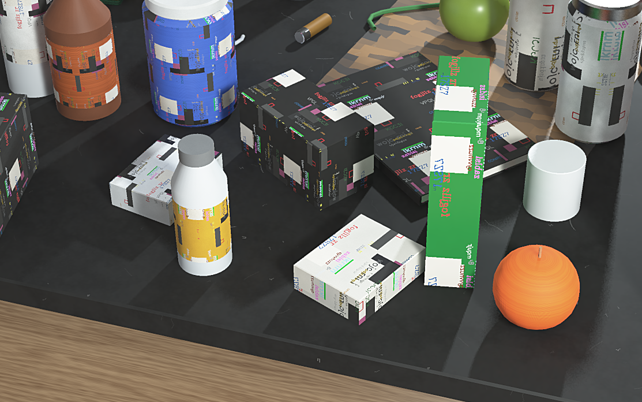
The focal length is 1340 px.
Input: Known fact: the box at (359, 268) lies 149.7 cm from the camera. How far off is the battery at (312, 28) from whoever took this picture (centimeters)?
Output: 194.7 cm
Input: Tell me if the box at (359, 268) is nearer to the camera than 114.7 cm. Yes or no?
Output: no
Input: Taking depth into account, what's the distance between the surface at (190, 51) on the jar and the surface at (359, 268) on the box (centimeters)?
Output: 39.2 cm
